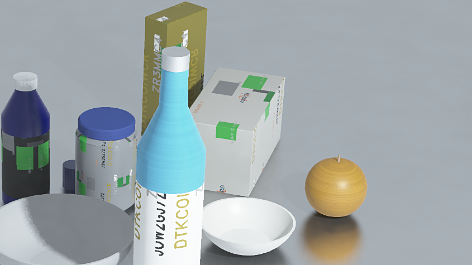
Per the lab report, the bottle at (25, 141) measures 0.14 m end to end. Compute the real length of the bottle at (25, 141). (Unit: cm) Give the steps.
True span ≈ 14.0 cm (as stated)
There's nothing to calculate: the length is 14.0 cm.
